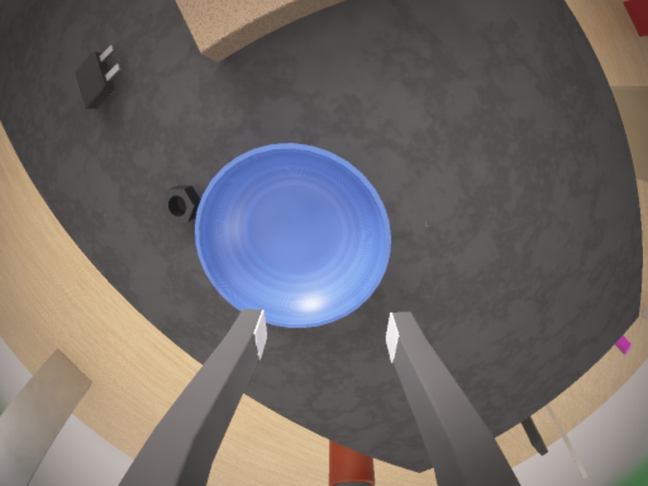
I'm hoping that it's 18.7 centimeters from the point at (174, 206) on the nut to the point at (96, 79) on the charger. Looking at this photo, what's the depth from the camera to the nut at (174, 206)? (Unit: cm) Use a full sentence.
Seen from the camera, the nut at (174, 206) lies at a depth of 18.7 centimeters.

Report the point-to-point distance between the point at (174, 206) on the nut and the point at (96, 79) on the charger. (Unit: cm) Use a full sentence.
The point at (174, 206) on the nut and the point at (96, 79) on the charger are 13.3 centimeters apart.

